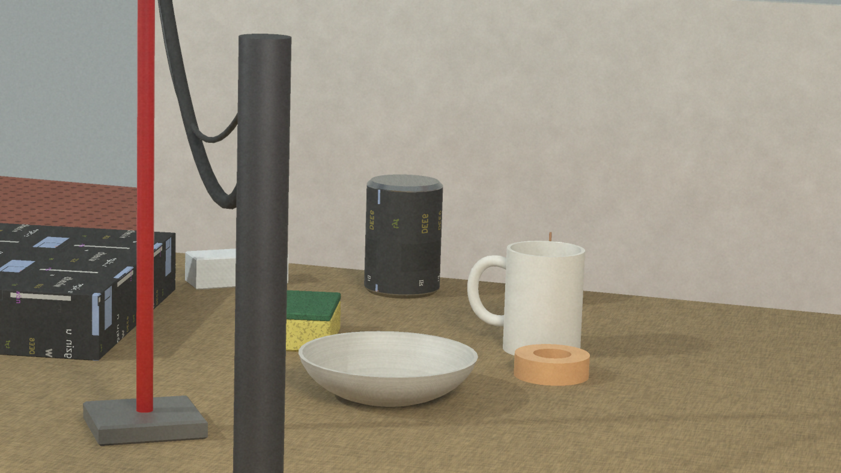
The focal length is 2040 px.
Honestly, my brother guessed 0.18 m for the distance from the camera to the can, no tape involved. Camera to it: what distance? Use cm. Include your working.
True size ≈ 12.0 cm
Opposite edges: (401, 298), (405, 175)
Apparent size = √((405 - 401)² + (298 - 175)²) = 123 px
Depth = focal length · true size / apparent size = 2040 · 12.0 / 123 = 199.0 cm
